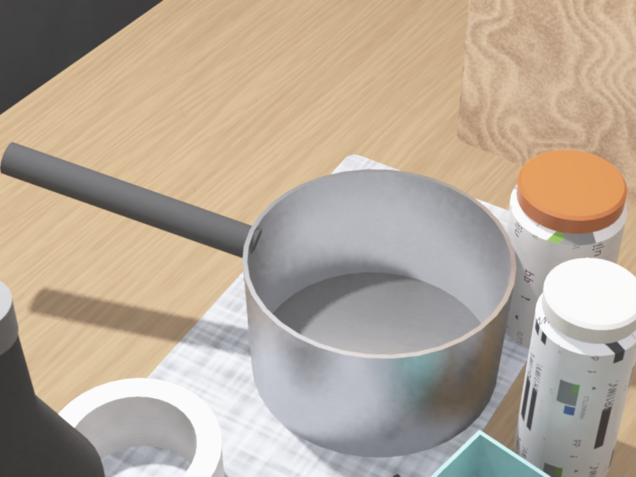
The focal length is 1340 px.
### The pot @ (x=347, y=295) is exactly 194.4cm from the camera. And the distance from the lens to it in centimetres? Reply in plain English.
Based on your figure, 194.4cm.

